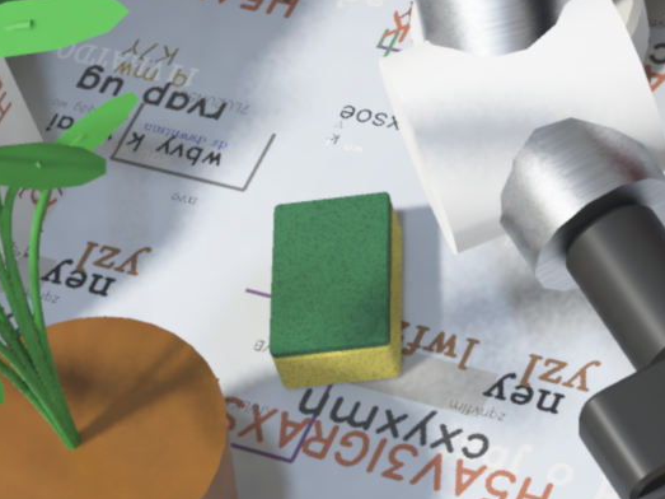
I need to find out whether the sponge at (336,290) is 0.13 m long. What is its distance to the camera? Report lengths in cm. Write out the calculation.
True size ≈ 9.4 cm
Opposite edges: (335, 197), (335, 383)
Size in pixels = 383 - 197 = 186 px
Focal length ≈ 3050 px
Depth = focal length * true size / size in pixels = 3050 * 9.4 / 186 = 154.1 cm
